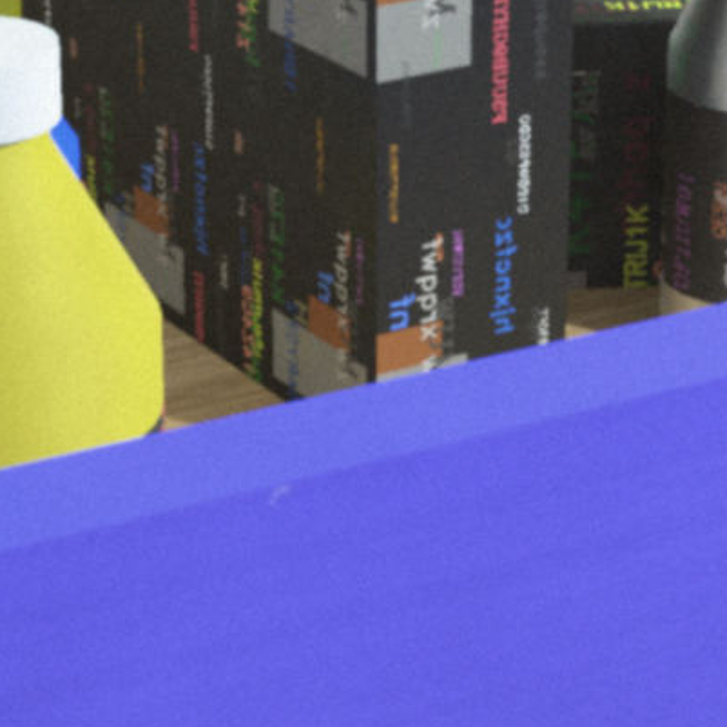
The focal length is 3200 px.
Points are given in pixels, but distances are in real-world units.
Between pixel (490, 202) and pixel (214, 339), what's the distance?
about 0.101 m
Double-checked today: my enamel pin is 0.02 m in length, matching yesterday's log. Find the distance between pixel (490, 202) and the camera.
about 0.748 m
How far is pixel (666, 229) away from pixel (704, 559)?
about 0.407 m
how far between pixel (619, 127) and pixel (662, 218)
about 0.032 m
